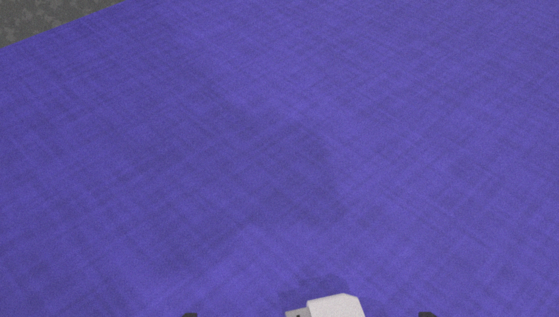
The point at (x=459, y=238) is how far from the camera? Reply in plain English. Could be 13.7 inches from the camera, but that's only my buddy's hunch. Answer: The camera is separated from the point at (x=459, y=238) by 10.7 inches.
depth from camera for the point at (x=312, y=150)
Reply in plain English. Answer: The point at (x=312, y=150) sits 12.6 inches from the camera.
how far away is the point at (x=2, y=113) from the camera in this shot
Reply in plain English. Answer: The point at (x=2, y=113) has a depth from the camera of 13.6 inches.
